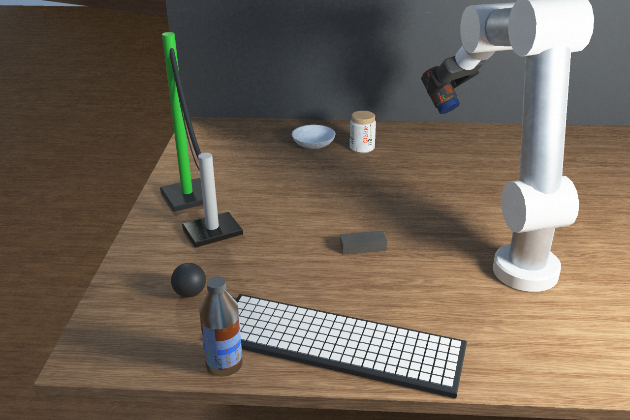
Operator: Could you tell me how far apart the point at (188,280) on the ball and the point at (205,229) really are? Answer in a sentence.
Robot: The Euclidean distance from the point at (188,280) on the ball to the point at (205,229) measures 23.4 centimeters.
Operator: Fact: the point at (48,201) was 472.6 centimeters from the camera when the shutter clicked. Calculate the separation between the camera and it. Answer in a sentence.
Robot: Seen from the camera, the point at (48,201) lies at a depth of 472.6 centimeters.
